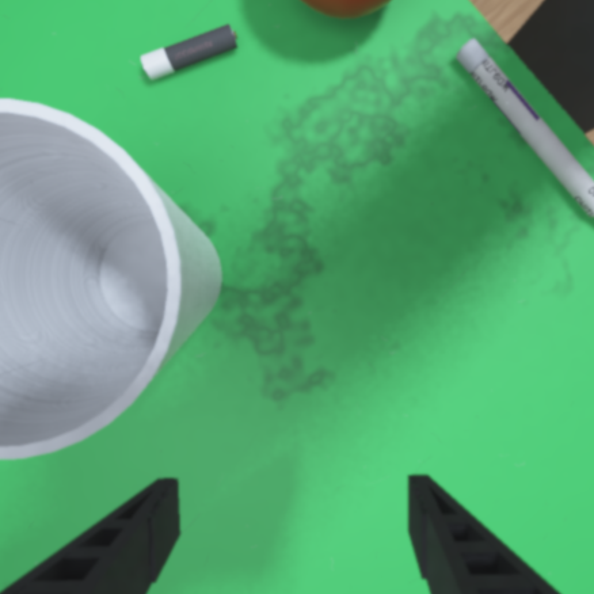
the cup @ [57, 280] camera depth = 0.177 m.
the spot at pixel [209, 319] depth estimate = 0.208 m.
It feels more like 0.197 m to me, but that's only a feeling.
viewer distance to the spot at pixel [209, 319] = 0.208 m.
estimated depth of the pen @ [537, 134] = 0.187 m.
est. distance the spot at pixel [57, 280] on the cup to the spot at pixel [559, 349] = 0.234 m.
